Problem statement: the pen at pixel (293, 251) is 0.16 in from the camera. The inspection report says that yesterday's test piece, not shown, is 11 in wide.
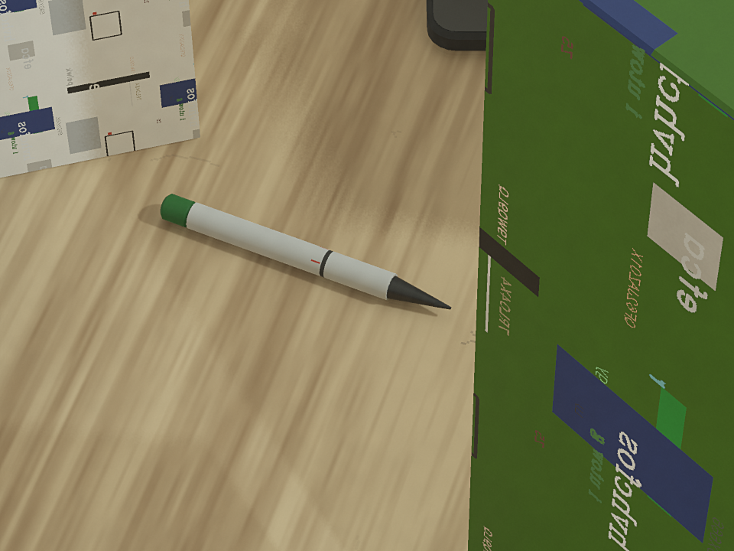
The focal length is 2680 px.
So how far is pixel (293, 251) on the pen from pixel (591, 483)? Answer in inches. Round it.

Roughly 10 in.

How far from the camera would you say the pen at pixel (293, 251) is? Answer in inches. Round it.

0.16 in can't be right. It looks like about 31 in.

